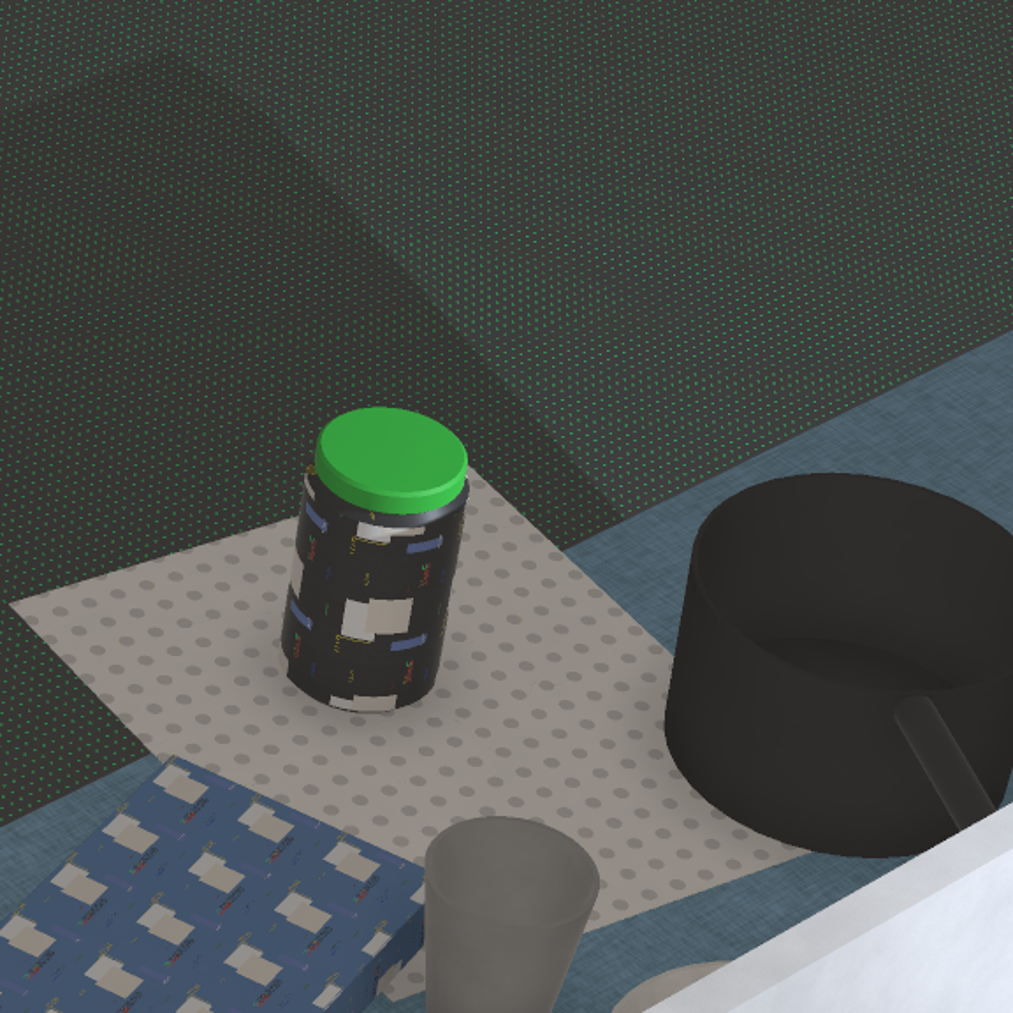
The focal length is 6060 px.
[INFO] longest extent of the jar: 0.17 meters.
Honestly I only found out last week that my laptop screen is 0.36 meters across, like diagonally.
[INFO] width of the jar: 0.09 meters.
